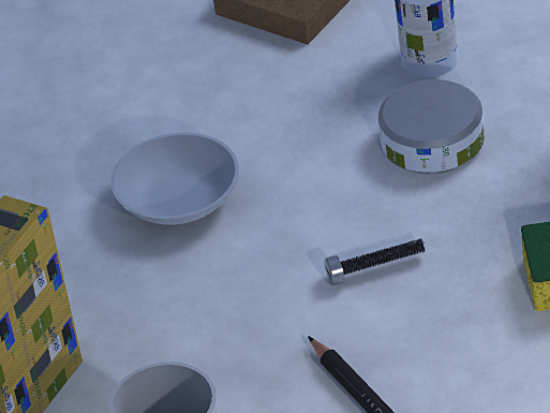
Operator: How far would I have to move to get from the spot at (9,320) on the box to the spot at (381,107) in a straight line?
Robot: 0.41 metres
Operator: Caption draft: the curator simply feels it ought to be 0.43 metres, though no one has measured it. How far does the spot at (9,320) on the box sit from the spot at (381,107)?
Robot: 0.41 metres
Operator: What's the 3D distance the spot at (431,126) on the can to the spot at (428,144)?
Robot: 0.02 metres
